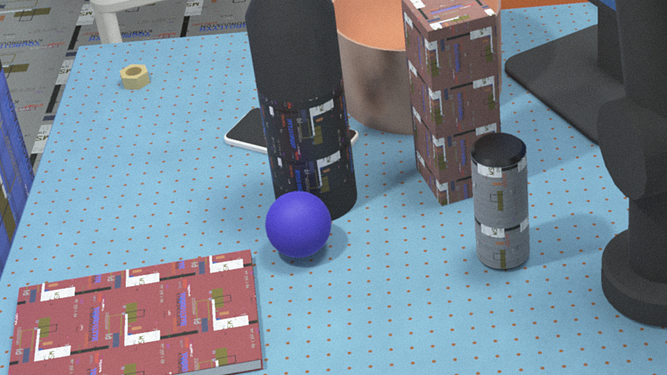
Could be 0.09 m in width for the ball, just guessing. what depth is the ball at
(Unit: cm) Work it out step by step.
Real span ≈ 6.5 cm
Edge pixels: (274, 247), (321, 201)
Apparent span = √((321 − 274)² + (247 − 201)²) = 66 px
Focal length ≈ 1290 px
Distance from the camera = focal length × real span / apparent span = 1290 × 6.5 / 66 = 127.0 cm
